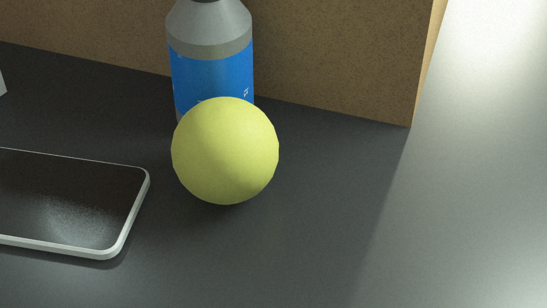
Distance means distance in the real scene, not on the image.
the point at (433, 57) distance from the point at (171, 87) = 208 mm
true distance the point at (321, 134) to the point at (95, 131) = 159 mm
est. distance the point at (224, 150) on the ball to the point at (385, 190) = 117 mm
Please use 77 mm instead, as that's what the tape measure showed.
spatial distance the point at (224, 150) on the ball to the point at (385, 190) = 77 mm
